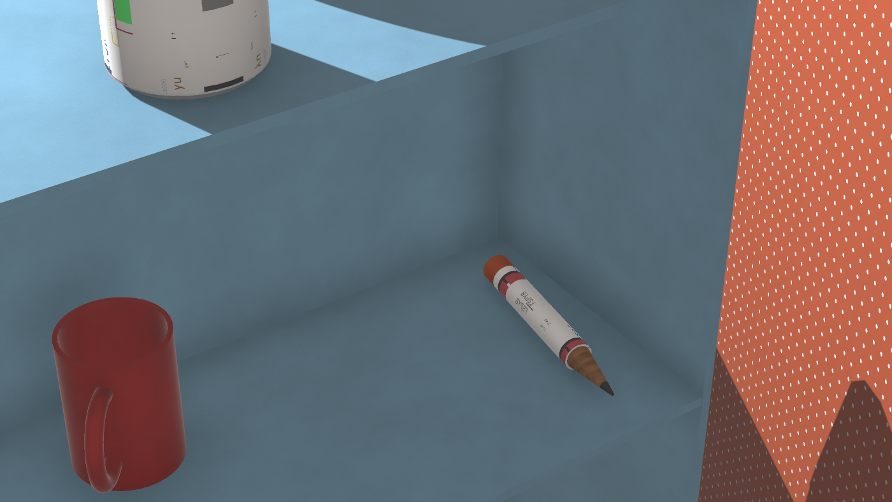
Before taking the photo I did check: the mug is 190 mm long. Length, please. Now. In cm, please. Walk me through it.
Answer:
Actual size = 19.0 cm, as given
There's nothing to calculate: the length is 19.0 cm.
